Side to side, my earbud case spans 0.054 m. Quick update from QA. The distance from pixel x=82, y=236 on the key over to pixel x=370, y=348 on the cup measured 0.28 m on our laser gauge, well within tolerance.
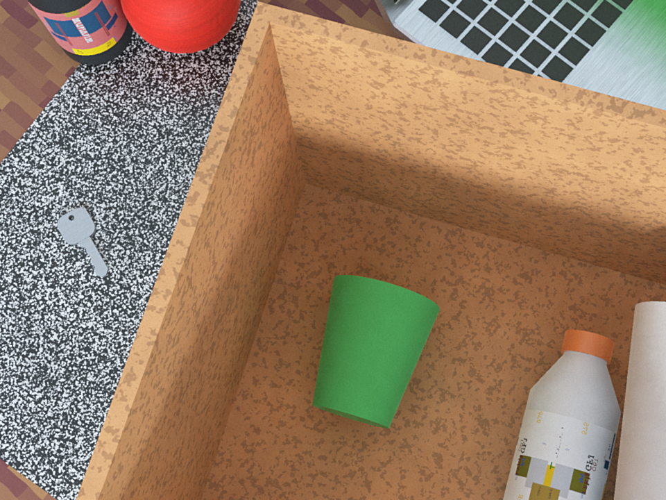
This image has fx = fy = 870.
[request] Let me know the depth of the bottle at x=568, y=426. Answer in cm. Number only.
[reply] 62.7
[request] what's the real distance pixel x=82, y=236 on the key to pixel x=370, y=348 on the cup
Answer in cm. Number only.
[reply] 28
